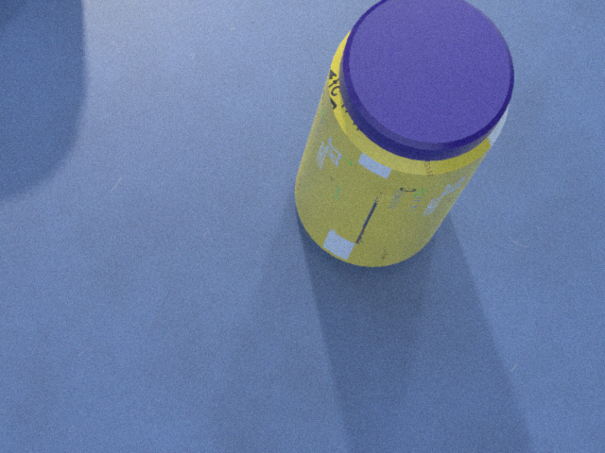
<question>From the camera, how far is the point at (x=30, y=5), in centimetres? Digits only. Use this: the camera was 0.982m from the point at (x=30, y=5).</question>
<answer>98.2</answer>
